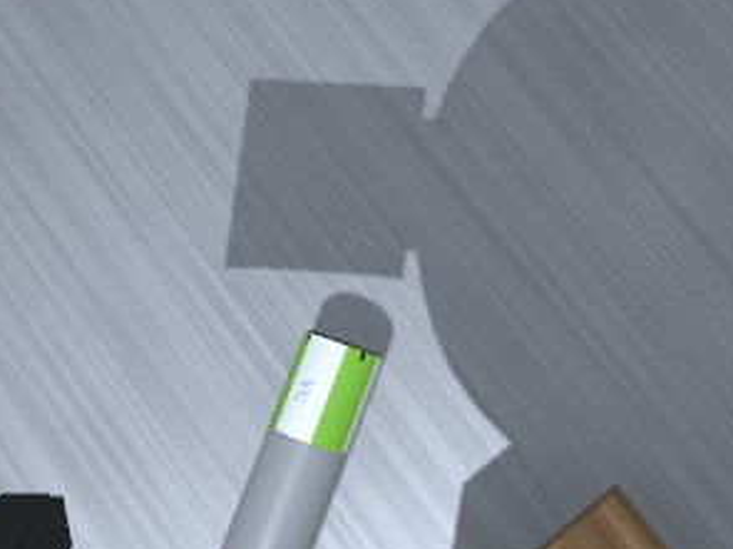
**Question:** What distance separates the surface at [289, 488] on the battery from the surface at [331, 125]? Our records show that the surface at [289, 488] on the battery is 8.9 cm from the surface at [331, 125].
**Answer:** 8.9 cm

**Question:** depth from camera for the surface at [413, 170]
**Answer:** 31.3 cm

